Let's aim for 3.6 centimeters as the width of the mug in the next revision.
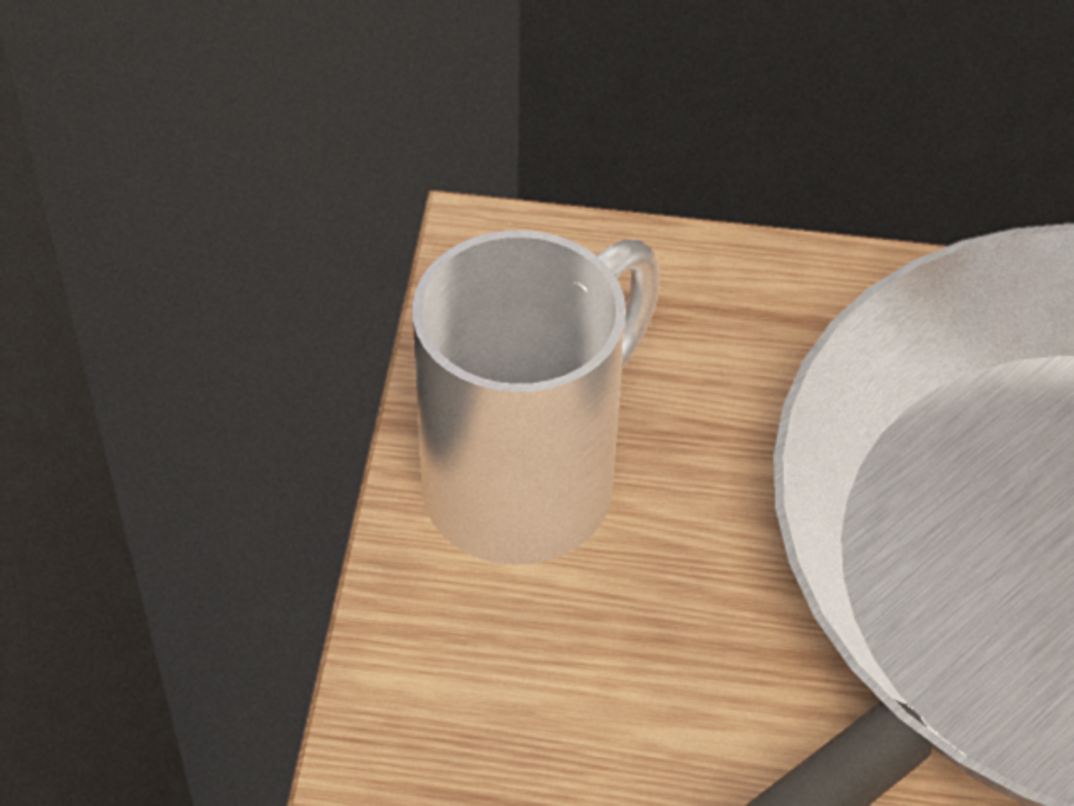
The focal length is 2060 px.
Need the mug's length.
11.2 centimeters.
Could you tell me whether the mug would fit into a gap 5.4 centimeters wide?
No.
